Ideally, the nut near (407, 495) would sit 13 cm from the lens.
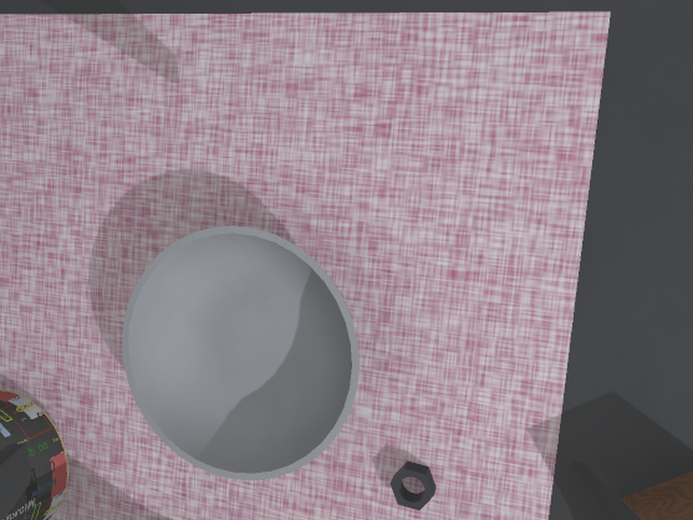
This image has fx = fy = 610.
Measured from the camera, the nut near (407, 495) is 25.9 cm away.
